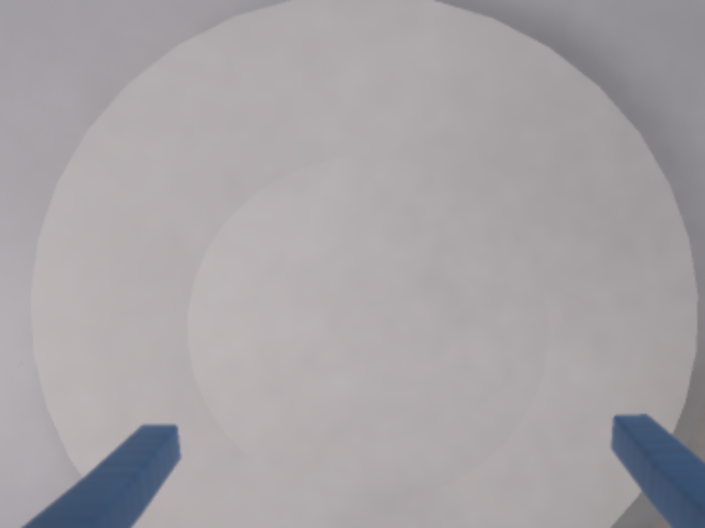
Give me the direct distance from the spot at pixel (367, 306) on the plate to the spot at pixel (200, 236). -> Around 6.2 cm.
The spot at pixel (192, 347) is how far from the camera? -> Depth: 21.8 cm.
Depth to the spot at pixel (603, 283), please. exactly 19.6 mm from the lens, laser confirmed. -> 19.6 mm can't be right. It looks like about 19.6 cm.
